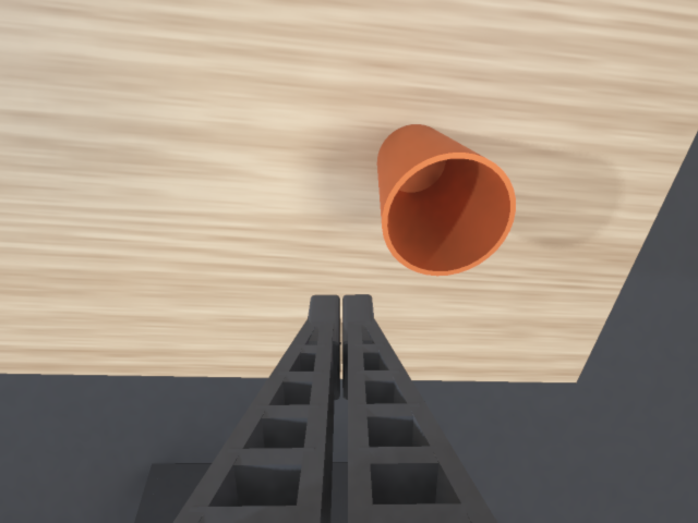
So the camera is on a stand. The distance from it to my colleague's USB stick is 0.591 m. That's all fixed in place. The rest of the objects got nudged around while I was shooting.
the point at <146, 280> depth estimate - 0.363 m
